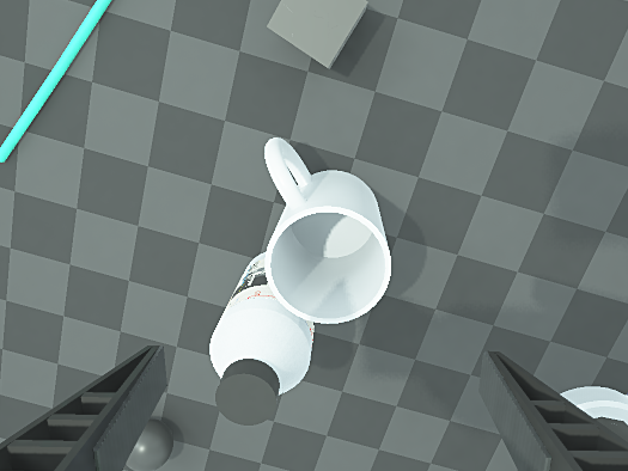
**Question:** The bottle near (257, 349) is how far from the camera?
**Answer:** 0.247 m

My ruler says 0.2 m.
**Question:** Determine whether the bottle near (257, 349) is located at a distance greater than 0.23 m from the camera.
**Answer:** No

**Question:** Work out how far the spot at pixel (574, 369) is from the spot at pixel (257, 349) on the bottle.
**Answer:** 0.213 m

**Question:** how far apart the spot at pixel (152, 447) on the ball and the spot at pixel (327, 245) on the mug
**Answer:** 0.169 m

